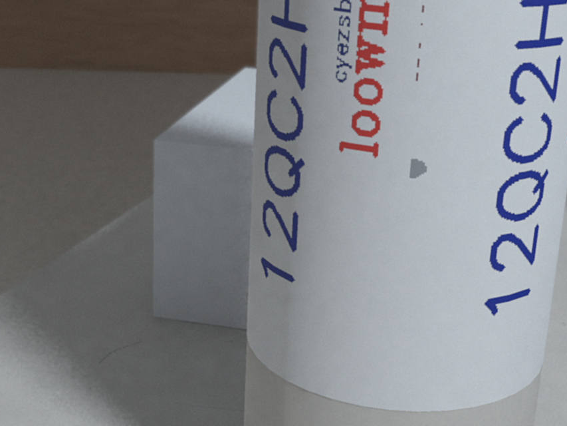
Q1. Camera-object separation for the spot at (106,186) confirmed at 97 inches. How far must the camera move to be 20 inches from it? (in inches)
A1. 77 inches

